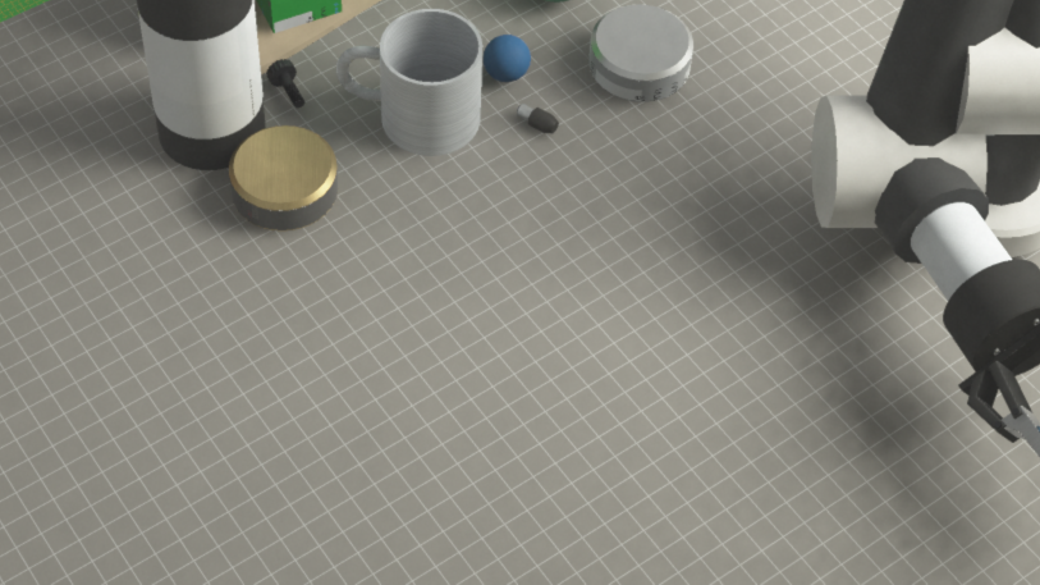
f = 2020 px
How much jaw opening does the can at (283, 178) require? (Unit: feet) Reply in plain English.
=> The can at (283, 178) has a width of 0.3ft.
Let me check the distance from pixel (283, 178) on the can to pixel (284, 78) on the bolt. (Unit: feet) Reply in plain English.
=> Straight-line distance, pixel (283, 178) on the can to pixel (284, 78) on the bolt: 0.4ft.
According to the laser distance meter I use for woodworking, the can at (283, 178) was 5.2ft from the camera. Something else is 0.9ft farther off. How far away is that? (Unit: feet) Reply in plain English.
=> That would be 6.1ft.
